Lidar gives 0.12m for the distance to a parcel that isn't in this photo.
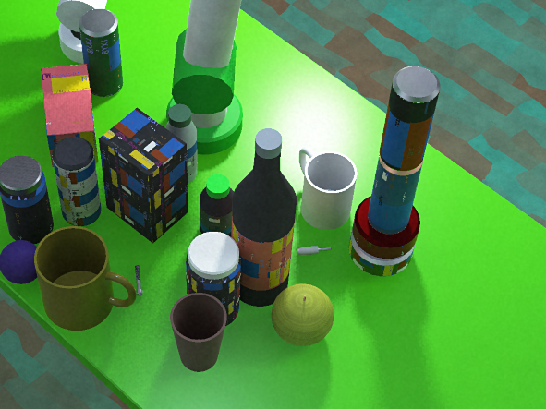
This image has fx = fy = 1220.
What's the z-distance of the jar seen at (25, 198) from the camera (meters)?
1.53m.
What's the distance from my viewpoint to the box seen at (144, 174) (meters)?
1.51m.
